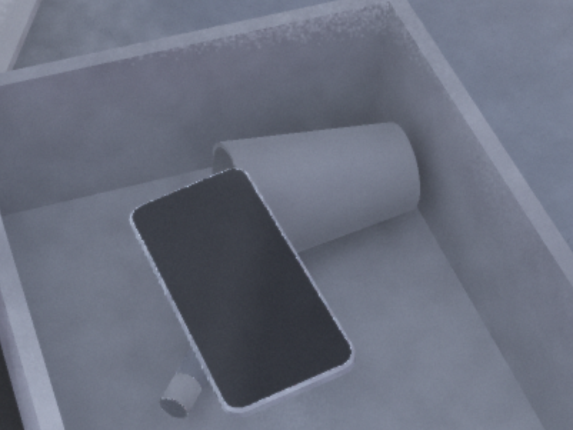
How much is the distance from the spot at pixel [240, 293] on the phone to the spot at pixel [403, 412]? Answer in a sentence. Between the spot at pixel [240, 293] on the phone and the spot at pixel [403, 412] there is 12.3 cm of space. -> Measured in 3D, the distance from the spot at pixel [240, 293] on the phone to the spot at pixel [403, 412] is 12.3 cm.
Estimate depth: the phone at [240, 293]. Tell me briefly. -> The scene depth at the phone at [240, 293] is 74.9 cm.
